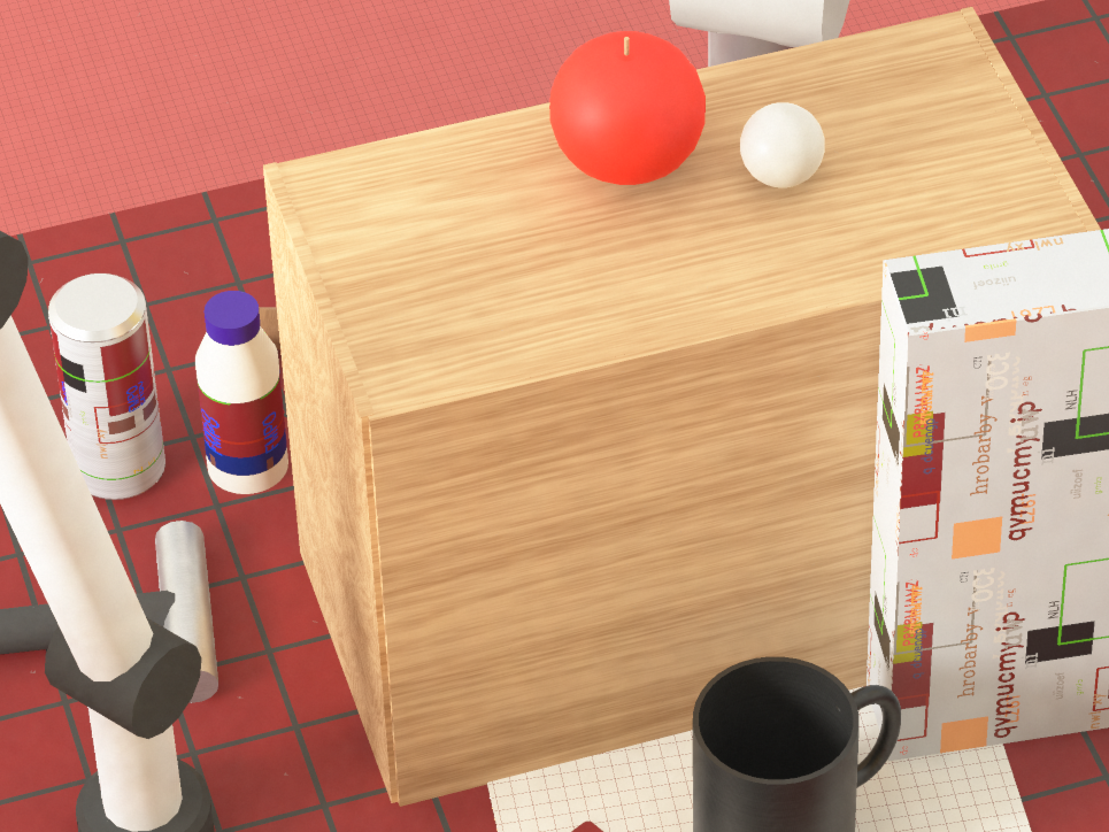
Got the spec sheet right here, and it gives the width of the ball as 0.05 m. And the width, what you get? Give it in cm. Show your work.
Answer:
Real span = 5.0 cm, as given
Answer: 5.0 cm
